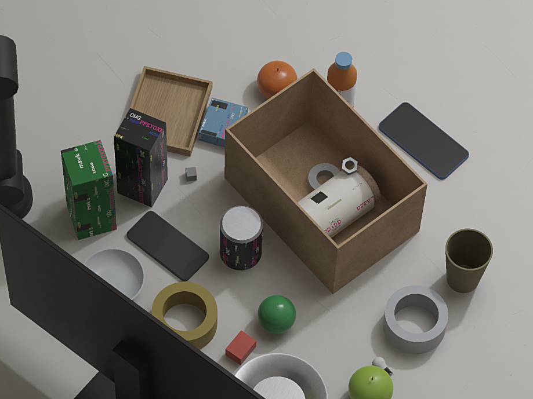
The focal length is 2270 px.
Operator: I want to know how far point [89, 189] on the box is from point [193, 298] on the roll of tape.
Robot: 26 cm
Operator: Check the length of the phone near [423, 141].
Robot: 16 cm
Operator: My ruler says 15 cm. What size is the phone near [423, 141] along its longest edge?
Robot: 15 cm
